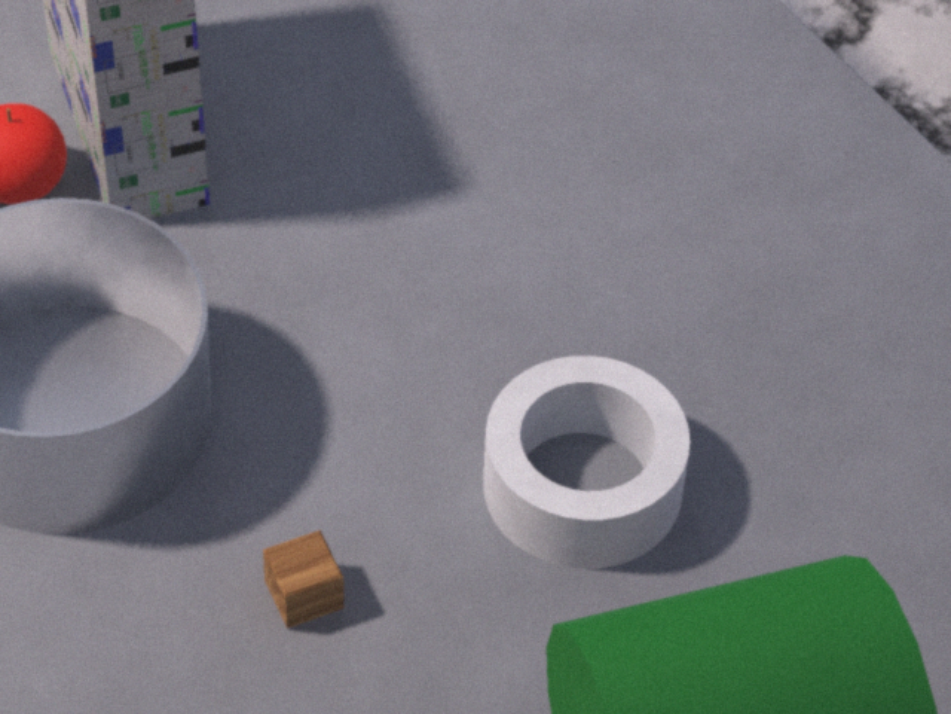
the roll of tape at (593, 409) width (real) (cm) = 11
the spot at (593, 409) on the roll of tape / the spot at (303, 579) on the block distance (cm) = 21
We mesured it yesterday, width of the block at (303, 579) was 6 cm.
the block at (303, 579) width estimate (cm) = 6
